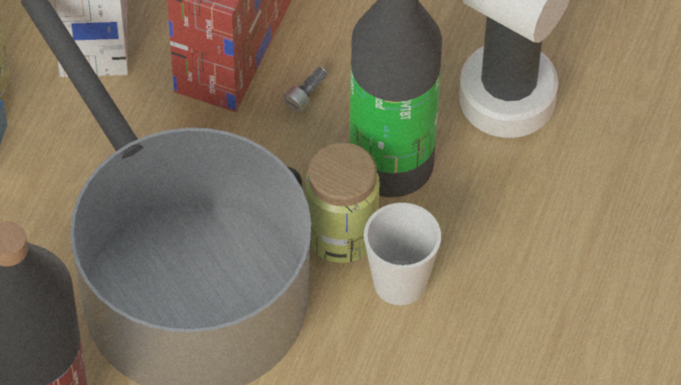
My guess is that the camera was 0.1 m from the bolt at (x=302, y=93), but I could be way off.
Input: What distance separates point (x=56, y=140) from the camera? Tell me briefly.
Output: The camera sees point (x=56, y=140) at a depth of 2.48 m.
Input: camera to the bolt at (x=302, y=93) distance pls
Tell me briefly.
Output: Along the camera's viewing axis, the bolt at (x=302, y=93) is 2.48 m out.
